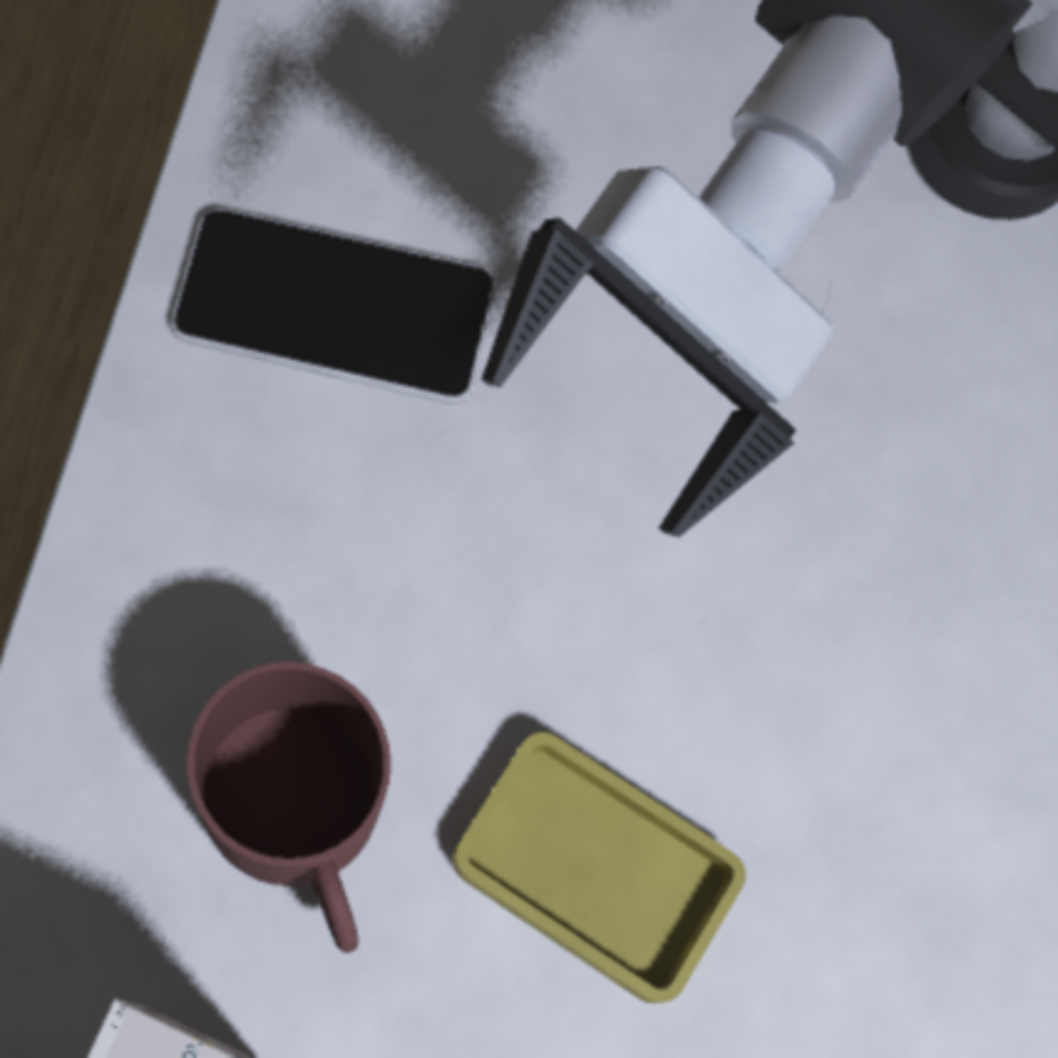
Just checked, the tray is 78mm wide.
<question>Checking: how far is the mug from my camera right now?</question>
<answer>857mm</answer>
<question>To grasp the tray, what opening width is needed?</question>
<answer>78mm</answer>
